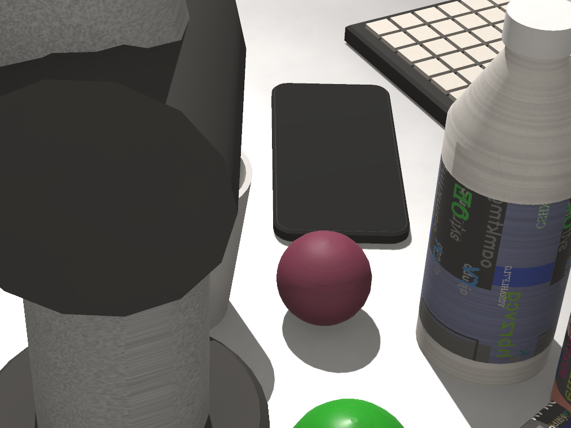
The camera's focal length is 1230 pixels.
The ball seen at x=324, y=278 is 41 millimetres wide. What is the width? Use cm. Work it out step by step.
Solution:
True size ≈ 4.1 cm (given)
No estimate is needed, so the answer is 4.1 cm.
